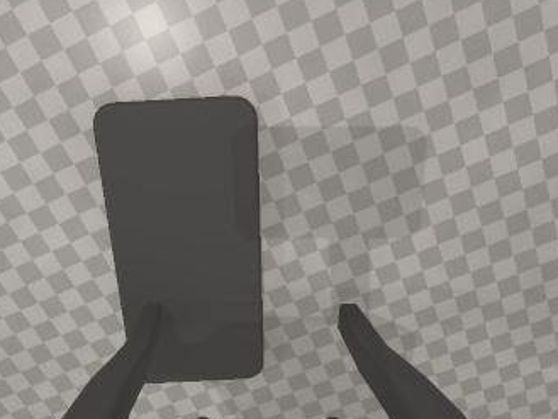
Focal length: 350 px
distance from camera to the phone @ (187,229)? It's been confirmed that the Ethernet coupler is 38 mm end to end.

Somewhere near 153 mm.

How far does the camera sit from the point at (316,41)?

I'd say 145 mm.

